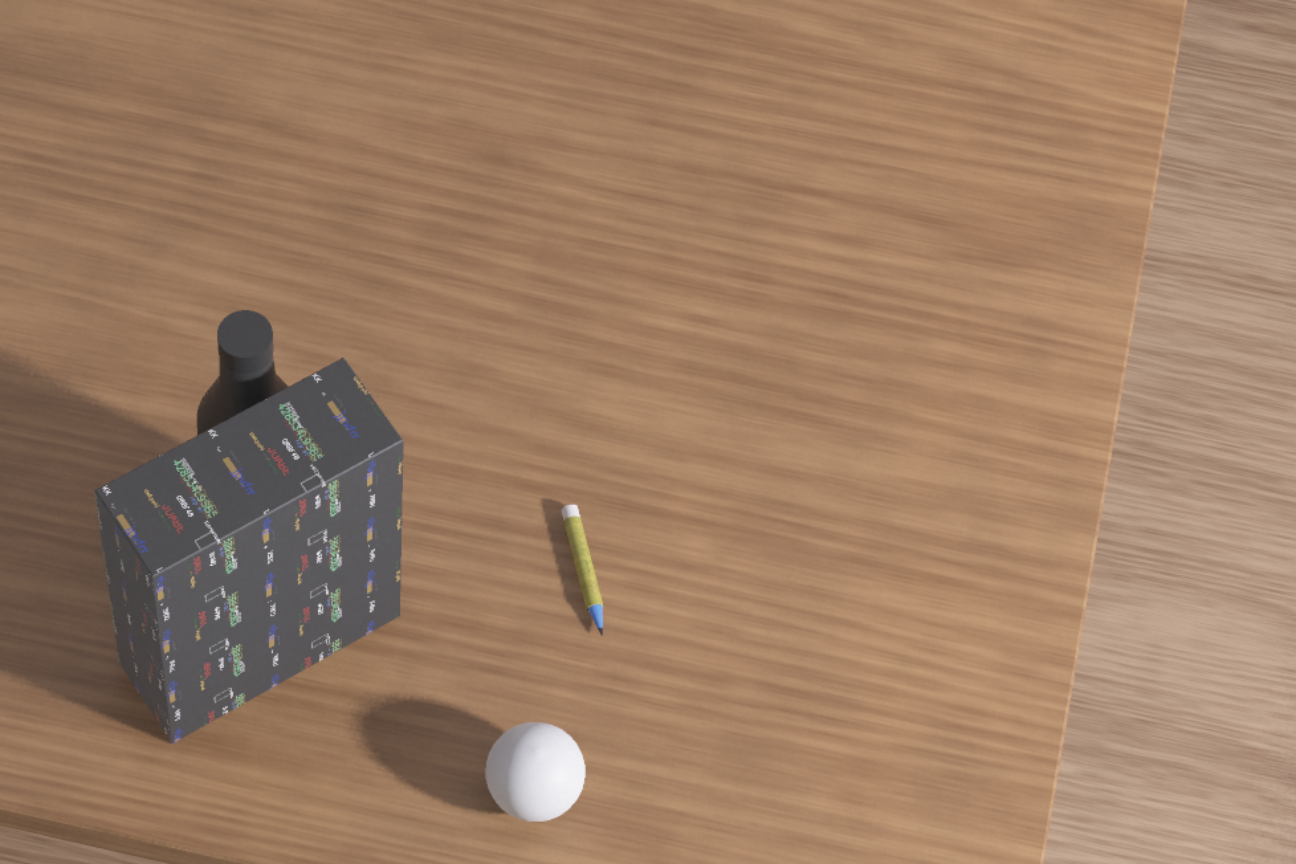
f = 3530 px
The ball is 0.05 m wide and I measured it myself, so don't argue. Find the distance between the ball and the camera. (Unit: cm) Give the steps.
Real size = 5.0 cm (from the question)
Endpoints: (486, 771), (583, 771)
Apparent size = 583 - 486 = 97 px
Distance = focal length * real size / apparent size = 3530 * 5.0 / 97 = 182.0 cm
